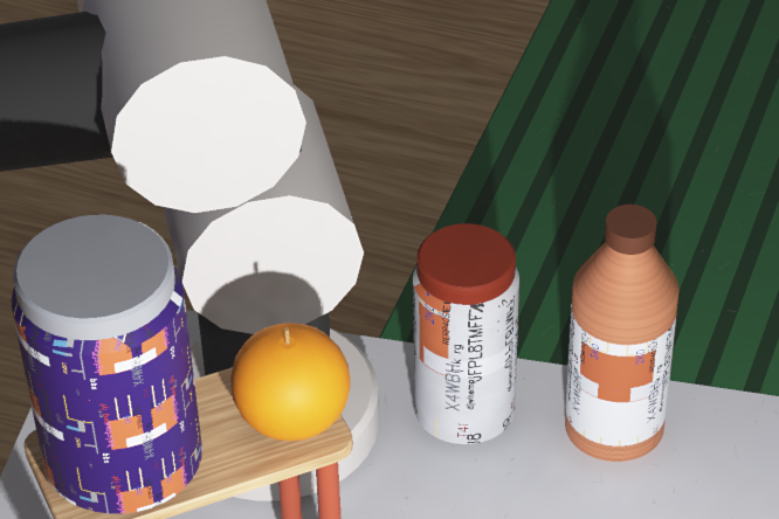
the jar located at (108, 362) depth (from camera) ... 113.2 centimetres.
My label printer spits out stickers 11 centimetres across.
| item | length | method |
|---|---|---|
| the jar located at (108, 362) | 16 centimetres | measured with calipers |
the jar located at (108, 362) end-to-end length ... 16 centimetres.
